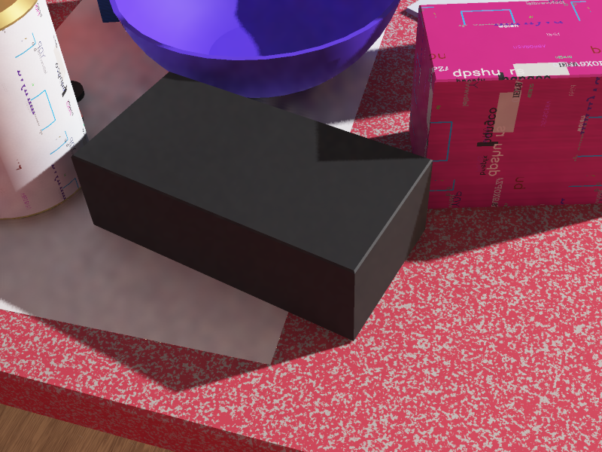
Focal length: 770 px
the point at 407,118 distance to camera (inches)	17
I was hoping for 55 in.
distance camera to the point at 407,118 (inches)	17
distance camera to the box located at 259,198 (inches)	13
